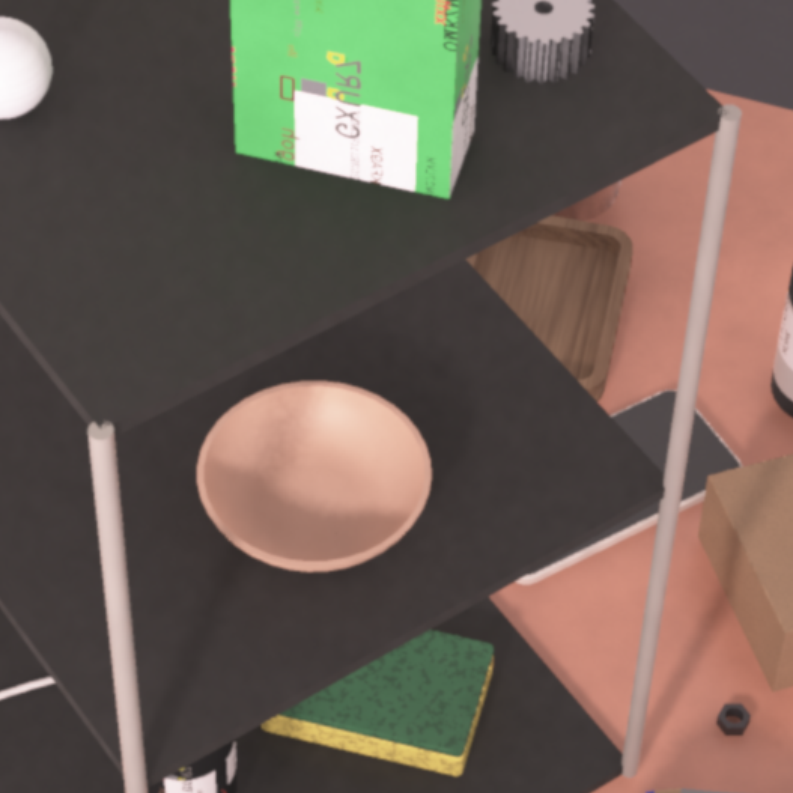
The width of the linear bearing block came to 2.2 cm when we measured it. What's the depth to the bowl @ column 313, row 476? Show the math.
True span ≈ 10.8 cm
Opposite edges: (197, 476), (431, 476)
Span in pixels = 431 - 197 = 234 px
Focal length ≈ 2930 px
Depth = focal length * true span / span in pixels = 2930 * 10.8 / 234 = 135.2 cm
